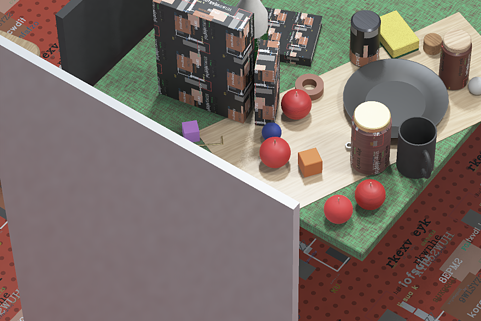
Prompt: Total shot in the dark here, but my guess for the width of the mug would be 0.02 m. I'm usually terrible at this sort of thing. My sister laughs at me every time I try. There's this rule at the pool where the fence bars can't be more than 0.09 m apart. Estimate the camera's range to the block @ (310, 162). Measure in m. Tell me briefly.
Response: Around 4.23 m.

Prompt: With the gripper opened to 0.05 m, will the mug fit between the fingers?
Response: no

